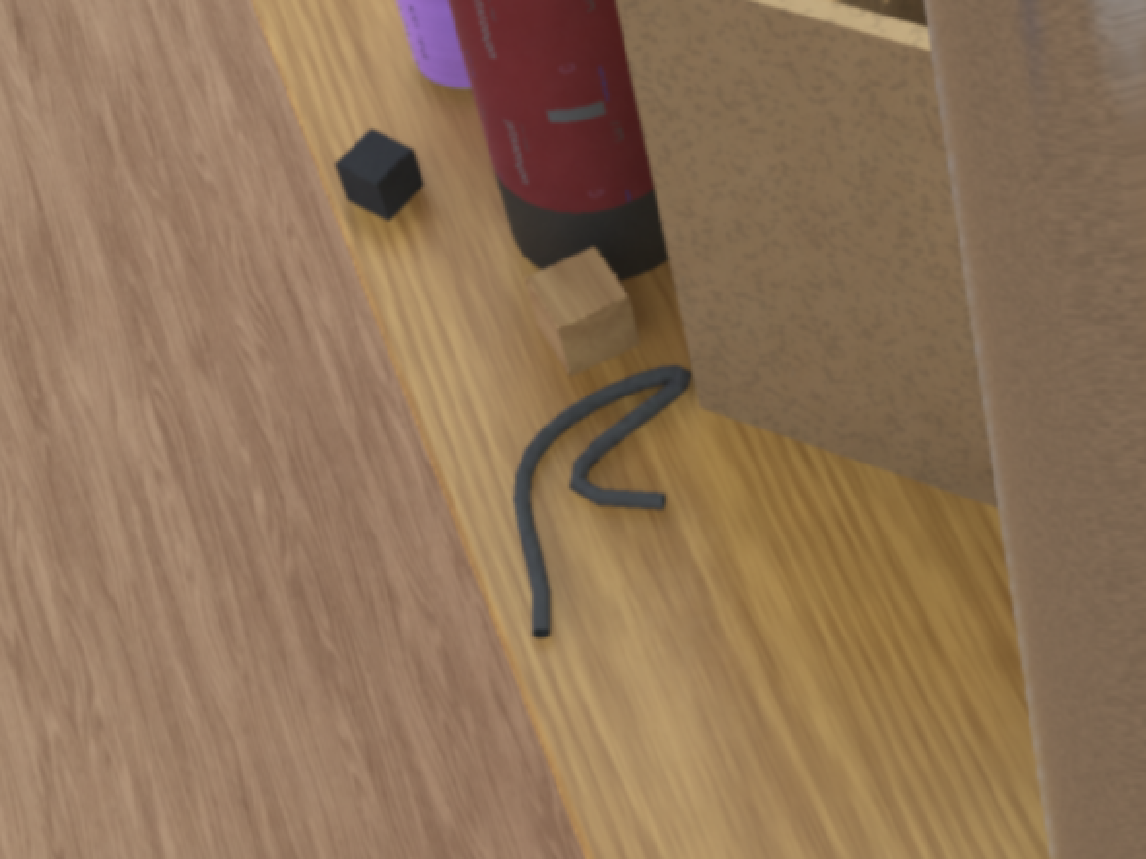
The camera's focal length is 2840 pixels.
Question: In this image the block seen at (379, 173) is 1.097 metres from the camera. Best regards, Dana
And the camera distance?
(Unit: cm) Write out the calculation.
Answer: Depth = 109.7 cm, as given
There's nothing to calculate: the depth is 109.7 cm.
